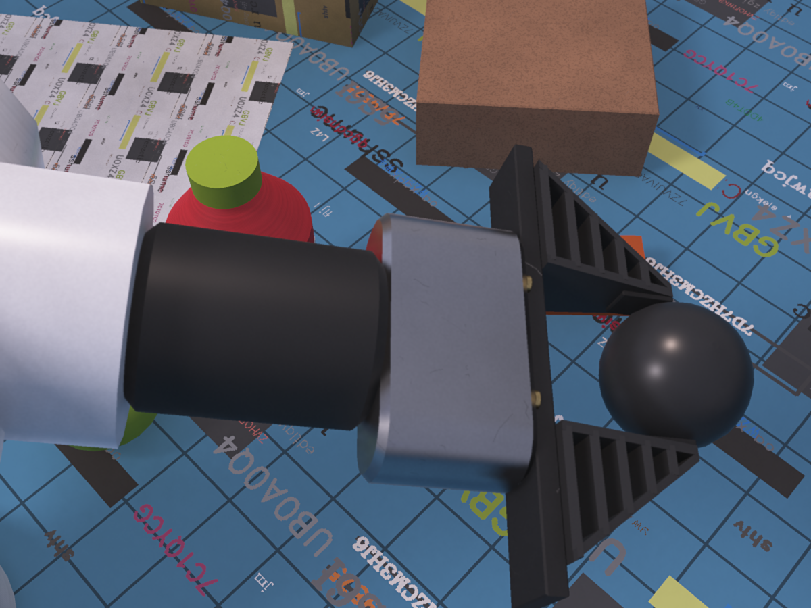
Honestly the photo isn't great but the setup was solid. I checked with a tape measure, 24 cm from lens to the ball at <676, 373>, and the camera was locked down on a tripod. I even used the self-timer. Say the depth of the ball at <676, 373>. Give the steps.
Depth = 24.0 cm (your figure)
No estimate is needed, so the answer is 24.0 cm.
